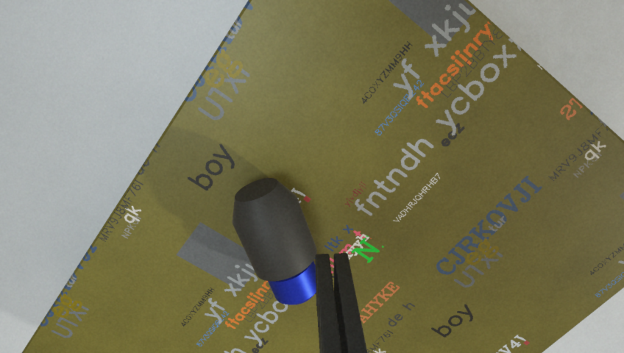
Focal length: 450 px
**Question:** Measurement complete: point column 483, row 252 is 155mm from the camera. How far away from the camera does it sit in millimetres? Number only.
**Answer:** 155

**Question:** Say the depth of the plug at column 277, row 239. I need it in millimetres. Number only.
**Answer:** 127

